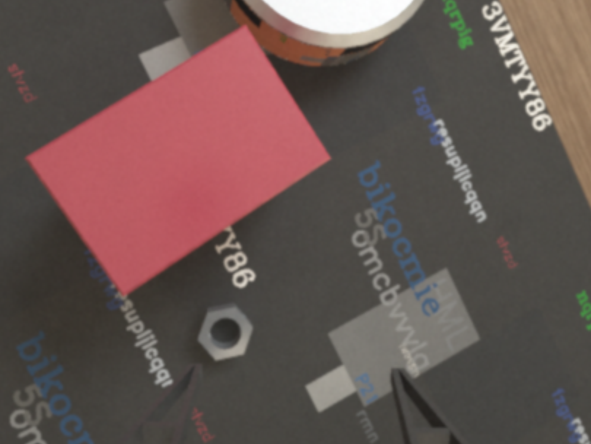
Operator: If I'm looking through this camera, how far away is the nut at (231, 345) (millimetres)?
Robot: Roughly 215 mm from the viewpoint.
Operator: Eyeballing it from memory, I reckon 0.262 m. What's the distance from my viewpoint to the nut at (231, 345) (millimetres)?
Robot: It's about 215 mm away.
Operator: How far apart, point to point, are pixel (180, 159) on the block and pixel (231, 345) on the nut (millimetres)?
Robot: I get 97 mm.
